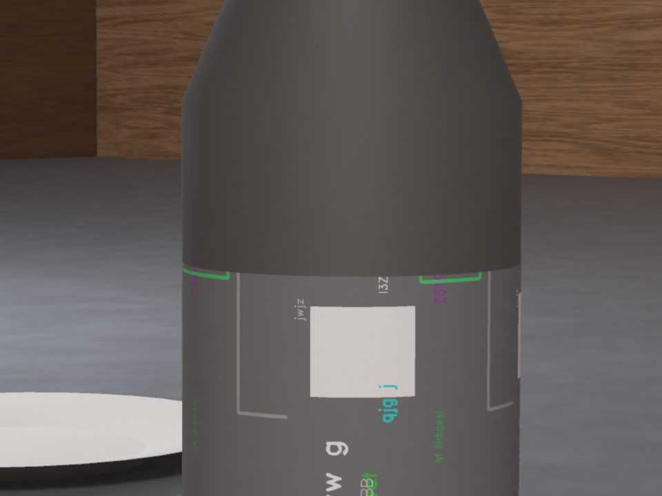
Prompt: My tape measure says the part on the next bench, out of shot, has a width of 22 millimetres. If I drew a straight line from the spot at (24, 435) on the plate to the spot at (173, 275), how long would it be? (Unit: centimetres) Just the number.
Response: 96

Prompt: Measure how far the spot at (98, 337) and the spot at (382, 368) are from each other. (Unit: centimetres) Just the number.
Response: 116.9

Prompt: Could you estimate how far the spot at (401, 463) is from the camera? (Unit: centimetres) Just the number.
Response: 46.8

